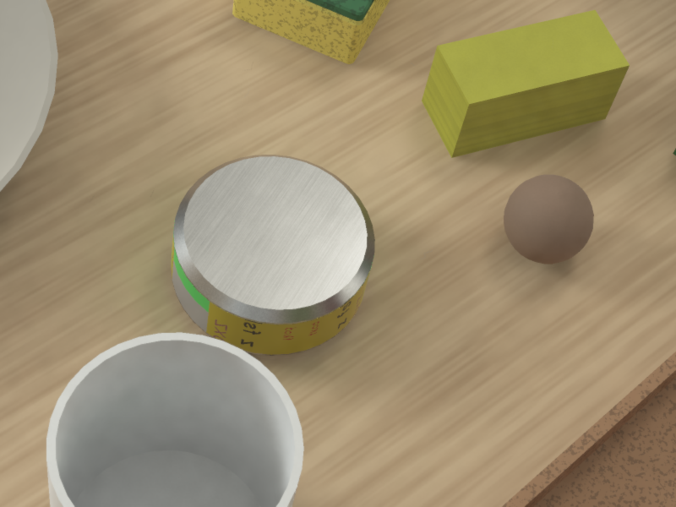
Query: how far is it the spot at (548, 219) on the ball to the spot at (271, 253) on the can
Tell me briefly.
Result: 12.3 centimetres
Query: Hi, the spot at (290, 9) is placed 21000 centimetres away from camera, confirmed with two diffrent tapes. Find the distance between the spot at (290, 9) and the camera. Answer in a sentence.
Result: 21000 centimetres can't be right. It looks like about 70.2 centimetres.
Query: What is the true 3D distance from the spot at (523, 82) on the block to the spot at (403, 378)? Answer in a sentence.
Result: That's roughly 15 centimetres.
